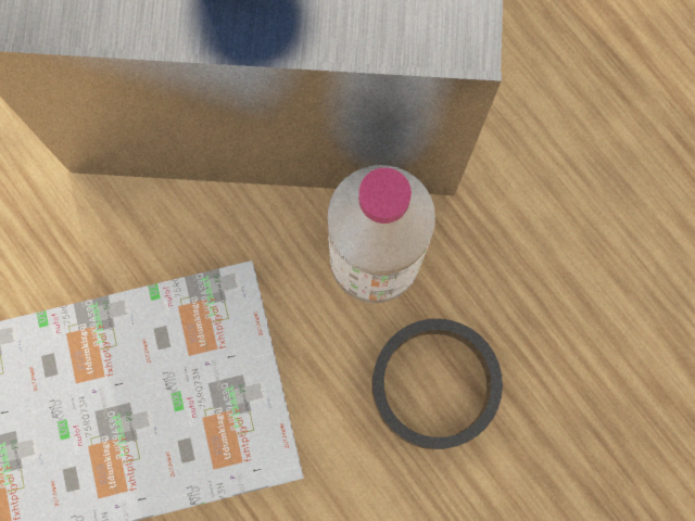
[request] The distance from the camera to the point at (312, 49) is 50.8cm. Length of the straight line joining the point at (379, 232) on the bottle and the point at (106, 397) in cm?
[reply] 23.5cm
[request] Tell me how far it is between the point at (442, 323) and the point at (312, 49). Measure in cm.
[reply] 23.7cm
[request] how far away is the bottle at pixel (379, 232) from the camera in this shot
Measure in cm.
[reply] 55.9cm
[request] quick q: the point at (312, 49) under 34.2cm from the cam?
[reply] no
